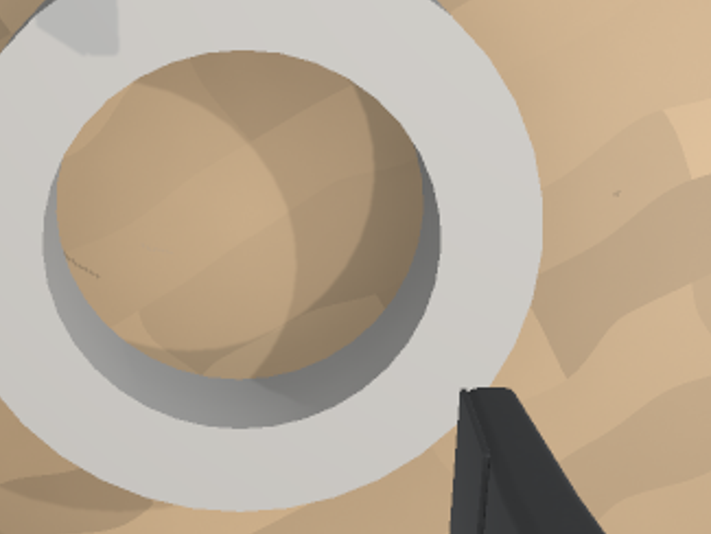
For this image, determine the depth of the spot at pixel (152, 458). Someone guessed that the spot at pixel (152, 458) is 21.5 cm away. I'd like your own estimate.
26.9 cm.
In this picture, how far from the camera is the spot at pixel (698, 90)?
27.9 cm.
